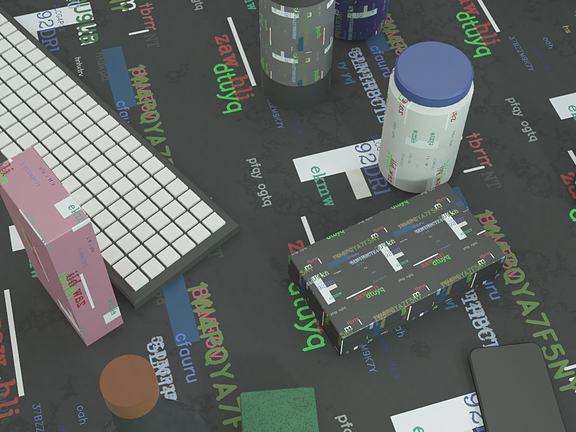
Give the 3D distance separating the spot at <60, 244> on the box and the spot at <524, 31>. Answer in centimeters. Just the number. 62.3
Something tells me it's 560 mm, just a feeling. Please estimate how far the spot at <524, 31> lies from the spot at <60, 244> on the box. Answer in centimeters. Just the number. 62.3
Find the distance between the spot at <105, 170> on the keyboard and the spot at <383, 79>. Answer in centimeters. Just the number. 32.4
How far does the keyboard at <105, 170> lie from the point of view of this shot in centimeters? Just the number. 92
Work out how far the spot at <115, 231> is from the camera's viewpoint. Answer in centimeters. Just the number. 87.4
